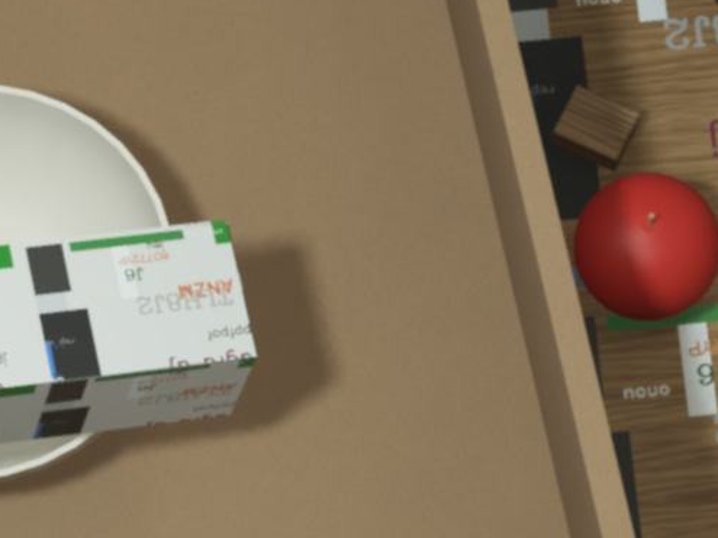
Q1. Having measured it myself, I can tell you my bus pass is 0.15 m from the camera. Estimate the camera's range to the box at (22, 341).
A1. 1.76 m

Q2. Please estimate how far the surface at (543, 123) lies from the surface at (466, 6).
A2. 0.12 m

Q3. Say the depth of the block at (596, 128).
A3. 1.95 m

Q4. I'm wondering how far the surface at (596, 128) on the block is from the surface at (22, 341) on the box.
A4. 0.34 m

